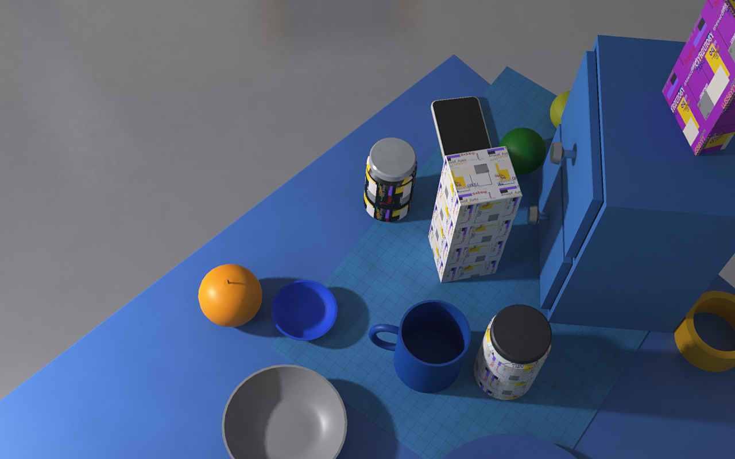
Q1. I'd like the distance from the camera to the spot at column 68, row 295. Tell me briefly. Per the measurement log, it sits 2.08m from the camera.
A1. The depth is 2.08m.

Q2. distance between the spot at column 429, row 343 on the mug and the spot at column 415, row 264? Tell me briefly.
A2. It comes to 0.12m.

